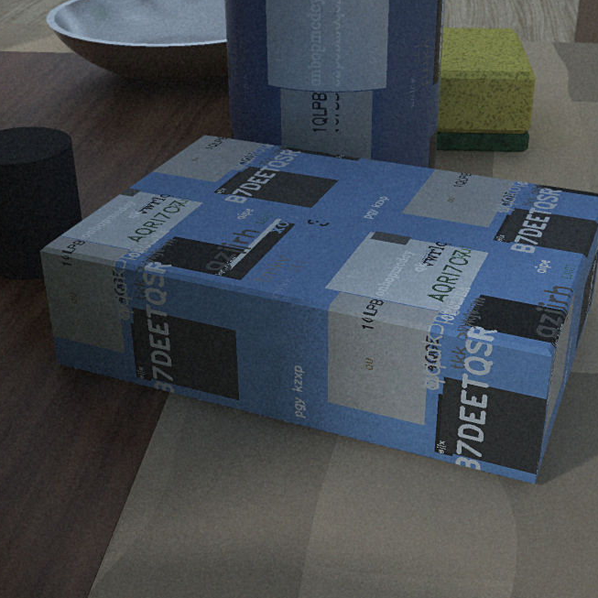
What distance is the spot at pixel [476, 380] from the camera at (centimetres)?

17

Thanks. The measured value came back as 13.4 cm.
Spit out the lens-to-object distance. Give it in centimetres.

13.4

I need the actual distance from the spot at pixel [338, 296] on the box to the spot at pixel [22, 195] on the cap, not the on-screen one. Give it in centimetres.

7.5

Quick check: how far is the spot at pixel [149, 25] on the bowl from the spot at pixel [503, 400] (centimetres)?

24.7

